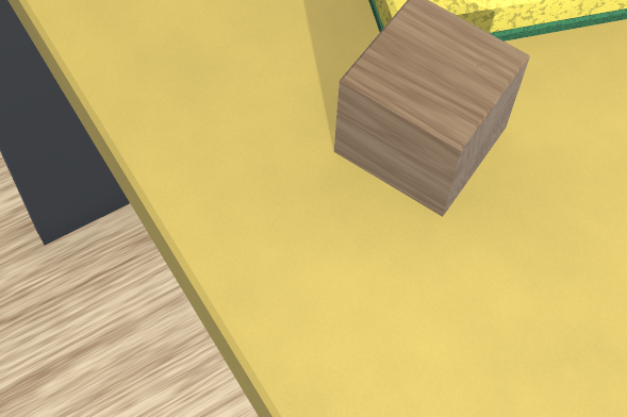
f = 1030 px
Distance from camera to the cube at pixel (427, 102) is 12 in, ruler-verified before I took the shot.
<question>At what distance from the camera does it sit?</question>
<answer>12 in</answer>
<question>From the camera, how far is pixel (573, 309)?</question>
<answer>approximately 12.6 in</answer>
